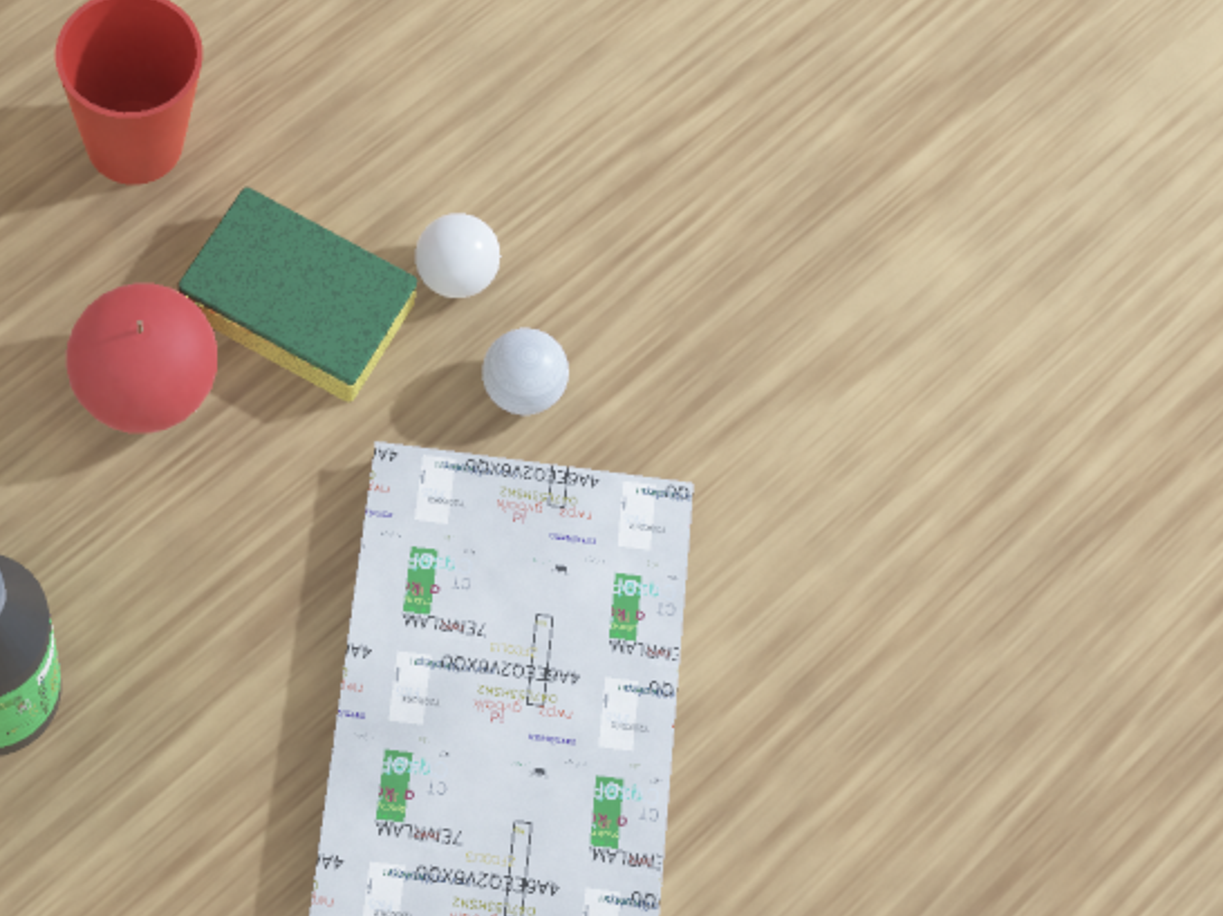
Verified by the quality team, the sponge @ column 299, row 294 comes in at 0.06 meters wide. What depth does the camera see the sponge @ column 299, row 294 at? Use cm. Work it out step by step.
Actual span = 6.0 cm, as given
Edges: (262, 355), (329, 231)
Span in pixels = sqrt((329 - 262)^2 + (355 - 231)^2) = 141 px
Focal length: about 2790 px
Distance = focal length * actual span / span in pixels = 2790 * 6.0 / 141 = 118.7 cm
